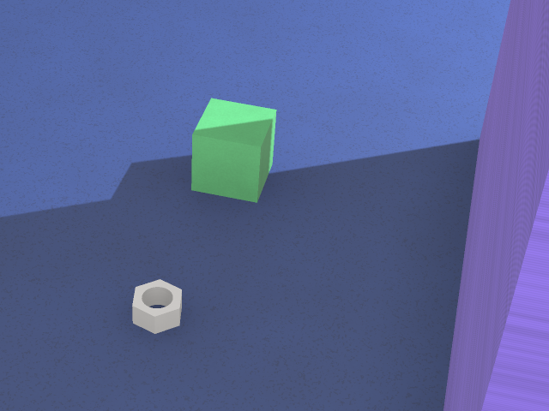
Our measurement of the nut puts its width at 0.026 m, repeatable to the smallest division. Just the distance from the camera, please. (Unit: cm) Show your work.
Actual size = 2.6 cm (from the question)
Opposite edges: (132, 306), (181, 306)
Size in pixels = 181 - 132 = 49 px
Focal length ≈ 1060 px
Distance from the camera = focal length * actual size / size in pixels = 1060 * 2.6 / 49 = 56.2 cm
